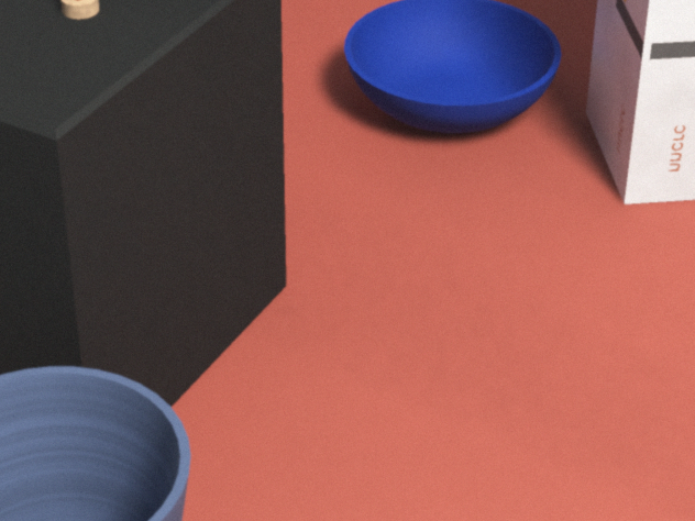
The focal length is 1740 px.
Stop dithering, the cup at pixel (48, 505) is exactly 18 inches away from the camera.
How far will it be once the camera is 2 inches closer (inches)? 16 inches.
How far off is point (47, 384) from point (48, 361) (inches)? 1.6 inches.
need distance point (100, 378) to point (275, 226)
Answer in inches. 5.1 inches.
